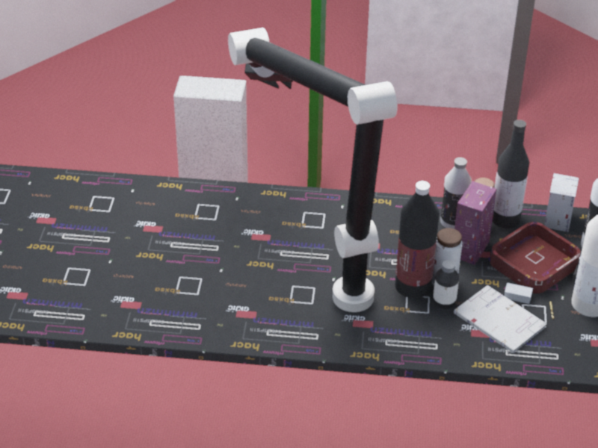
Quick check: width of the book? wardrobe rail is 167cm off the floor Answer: 17cm.
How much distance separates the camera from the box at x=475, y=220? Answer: 306cm.
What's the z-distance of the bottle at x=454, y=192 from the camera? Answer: 317cm.
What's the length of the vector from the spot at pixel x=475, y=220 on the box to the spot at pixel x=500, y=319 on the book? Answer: 24cm.
